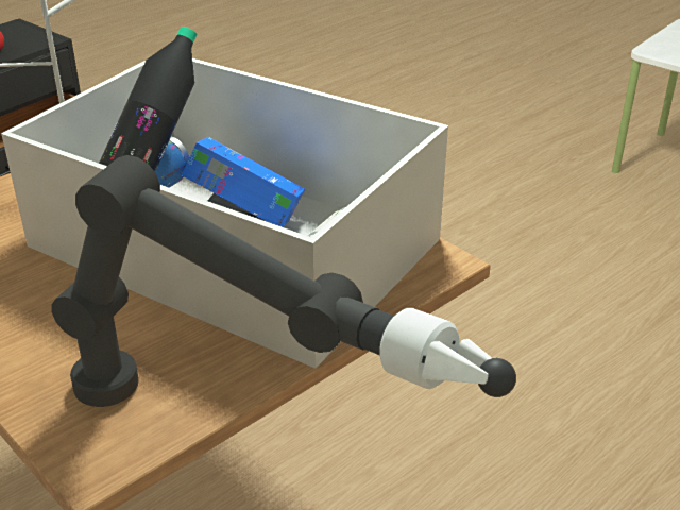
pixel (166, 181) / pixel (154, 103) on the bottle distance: 16 cm
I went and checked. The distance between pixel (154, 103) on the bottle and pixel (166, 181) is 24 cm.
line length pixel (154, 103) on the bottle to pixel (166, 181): 24 cm
